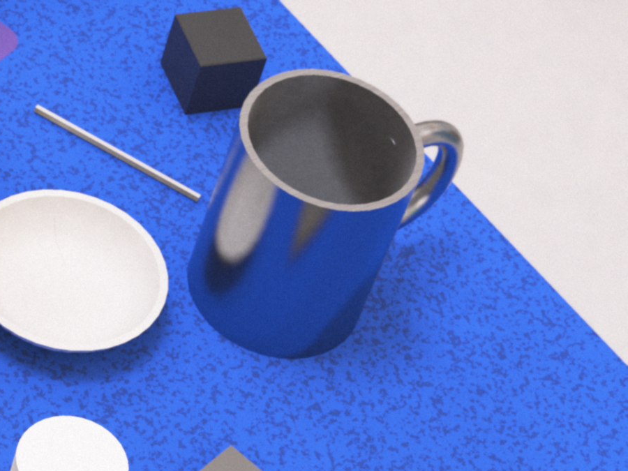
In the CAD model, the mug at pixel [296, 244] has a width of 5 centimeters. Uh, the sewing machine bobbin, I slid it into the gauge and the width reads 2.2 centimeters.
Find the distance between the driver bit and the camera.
77 centimeters
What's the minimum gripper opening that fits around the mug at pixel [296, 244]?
5 centimeters
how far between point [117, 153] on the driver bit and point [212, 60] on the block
4 centimeters
